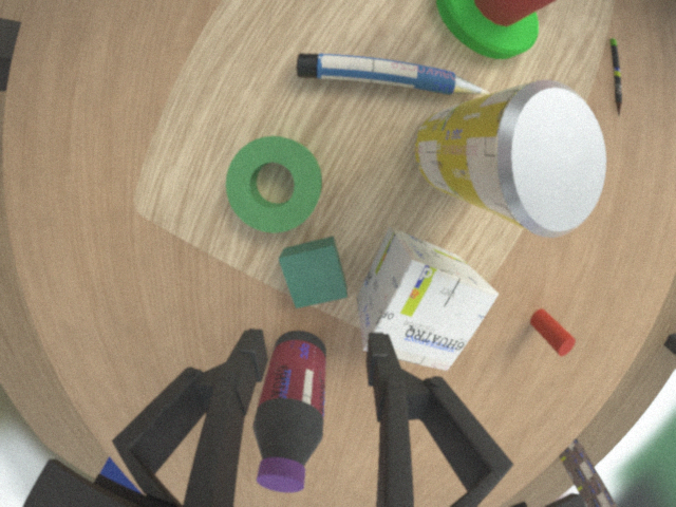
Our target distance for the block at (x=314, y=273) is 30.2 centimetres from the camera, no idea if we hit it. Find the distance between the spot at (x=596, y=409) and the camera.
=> 35 centimetres
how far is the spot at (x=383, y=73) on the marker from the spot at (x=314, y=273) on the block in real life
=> 14.9 centimetres
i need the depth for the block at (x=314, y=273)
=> 20.4 centimetres
